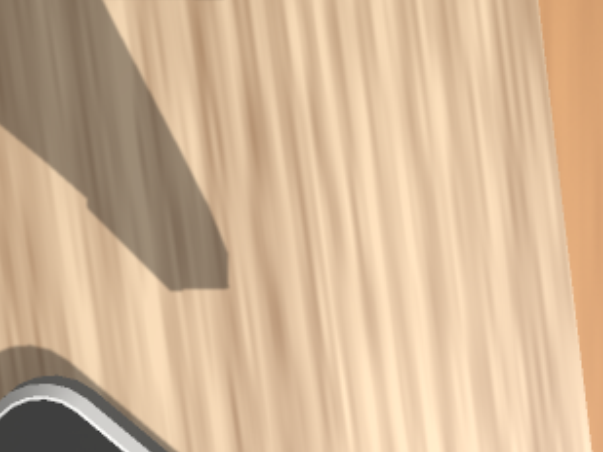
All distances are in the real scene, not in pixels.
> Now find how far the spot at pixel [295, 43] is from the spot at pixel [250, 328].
4.5 centimetres
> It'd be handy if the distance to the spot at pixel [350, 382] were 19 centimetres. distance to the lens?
17.6 centimetres
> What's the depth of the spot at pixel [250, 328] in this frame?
17.6 centimetres
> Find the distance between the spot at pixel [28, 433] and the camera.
17.1 centimetres
